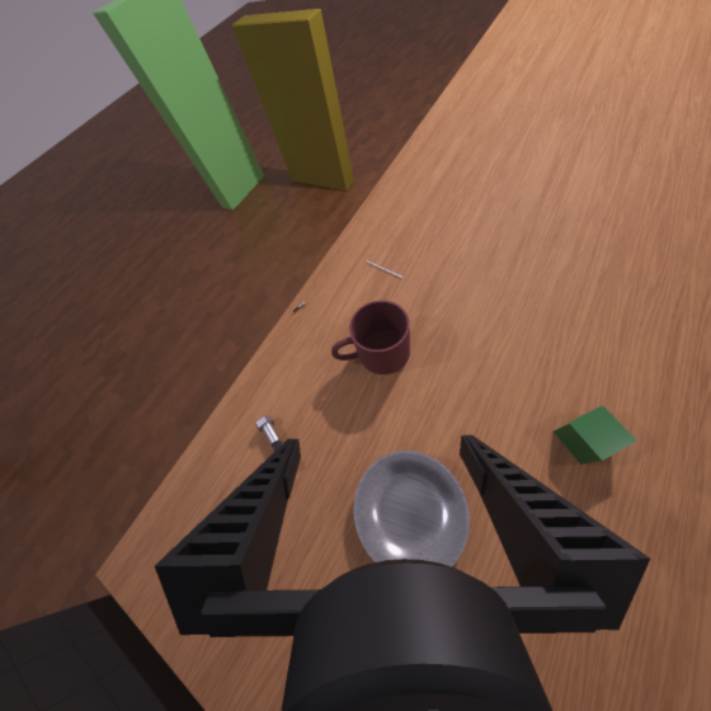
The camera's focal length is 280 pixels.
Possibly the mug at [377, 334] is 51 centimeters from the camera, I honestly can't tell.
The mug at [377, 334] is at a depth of 47 centimeters.
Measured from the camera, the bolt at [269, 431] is 41.4 centimeters away.
